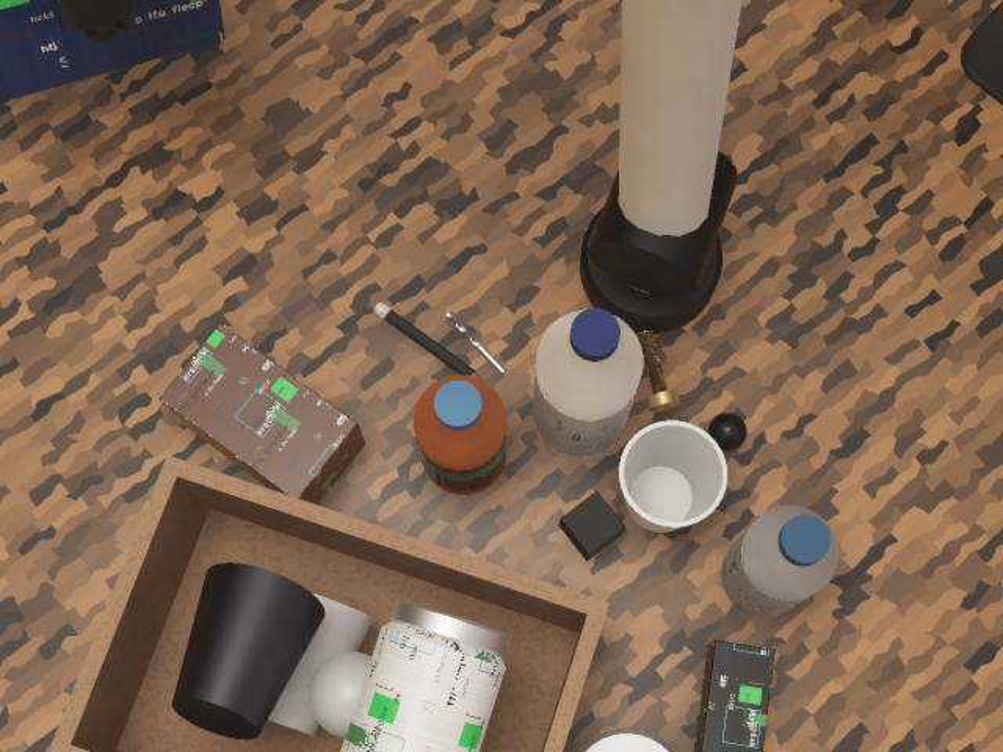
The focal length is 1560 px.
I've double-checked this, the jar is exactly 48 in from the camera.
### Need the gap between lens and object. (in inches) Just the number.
48

